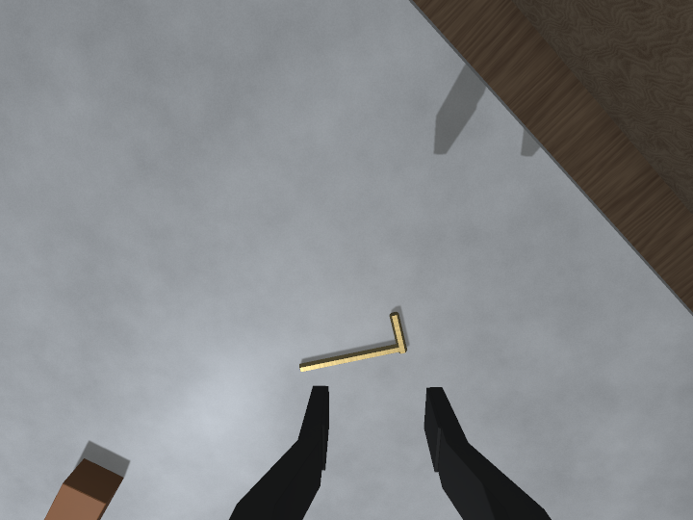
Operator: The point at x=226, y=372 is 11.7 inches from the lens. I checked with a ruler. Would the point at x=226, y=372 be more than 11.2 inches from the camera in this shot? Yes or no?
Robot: Yes
